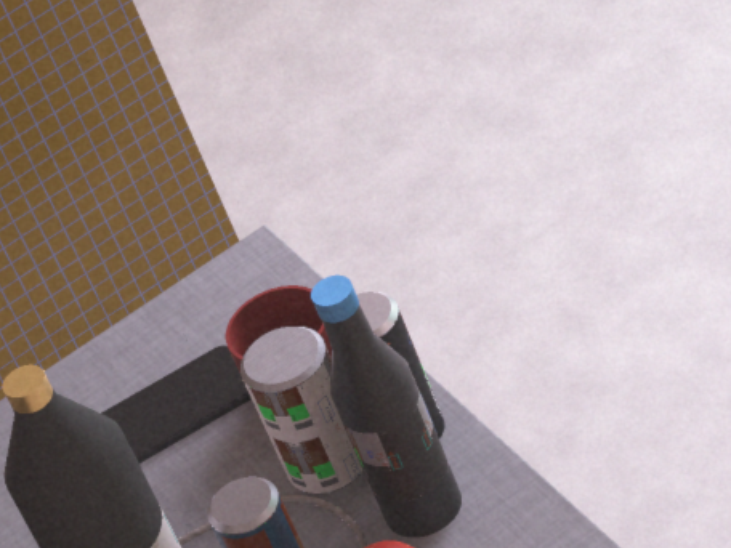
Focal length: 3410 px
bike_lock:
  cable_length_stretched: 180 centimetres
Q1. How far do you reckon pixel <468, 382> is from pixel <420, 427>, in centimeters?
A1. The Euclidean distance from pixel <468, 382> to pixel <420, 427> measures 115 centimetres.

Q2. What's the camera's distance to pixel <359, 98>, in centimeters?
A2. The distance between the lens and pixel <359, 98> is 399 centimetres.

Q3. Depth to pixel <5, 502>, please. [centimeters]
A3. The z-distance from the camera to pixel <5, 502> is 267 centimetres.

